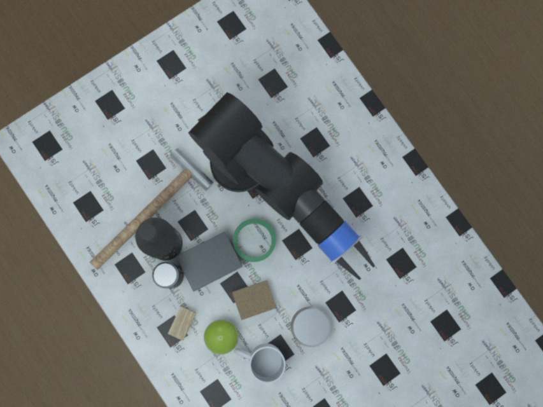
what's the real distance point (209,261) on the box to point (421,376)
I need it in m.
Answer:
0.52
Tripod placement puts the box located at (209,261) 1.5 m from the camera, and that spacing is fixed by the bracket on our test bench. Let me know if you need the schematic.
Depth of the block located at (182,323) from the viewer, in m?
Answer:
1.5
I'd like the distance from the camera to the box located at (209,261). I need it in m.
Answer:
1.5
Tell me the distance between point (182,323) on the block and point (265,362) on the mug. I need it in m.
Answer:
0.2
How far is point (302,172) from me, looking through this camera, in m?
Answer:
1.42
